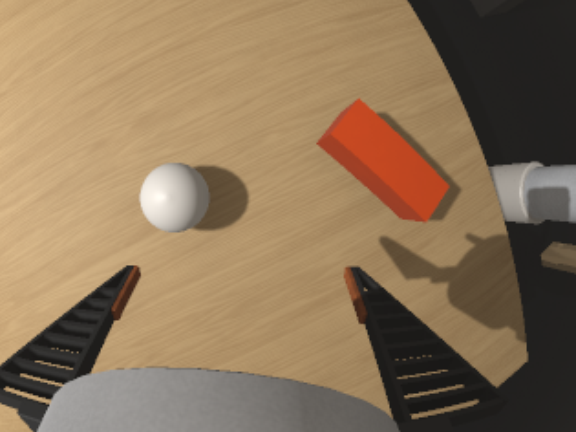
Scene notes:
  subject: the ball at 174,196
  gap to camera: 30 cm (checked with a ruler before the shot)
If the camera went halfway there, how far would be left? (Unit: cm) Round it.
15 cm

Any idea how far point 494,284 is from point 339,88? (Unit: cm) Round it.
38 cm

